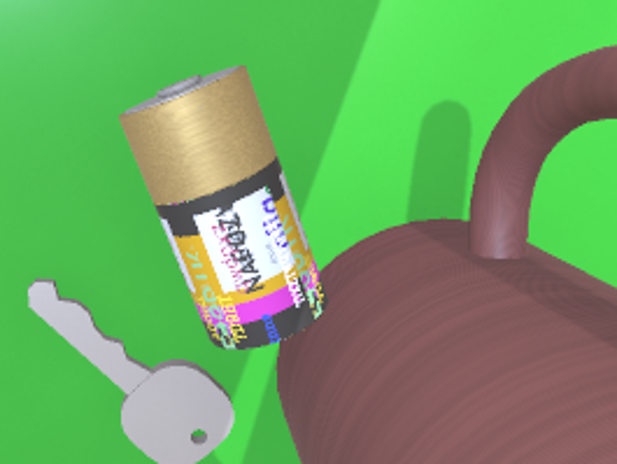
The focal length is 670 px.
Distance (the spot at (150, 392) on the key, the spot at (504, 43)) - 10.7 cm.
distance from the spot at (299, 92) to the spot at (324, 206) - 2.6 cm.
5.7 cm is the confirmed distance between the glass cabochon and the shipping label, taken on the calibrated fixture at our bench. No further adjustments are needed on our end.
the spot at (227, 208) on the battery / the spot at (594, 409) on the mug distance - 6.3 cm.
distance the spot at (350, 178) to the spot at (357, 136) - 0.9 cm.
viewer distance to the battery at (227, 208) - 12.1 cm.
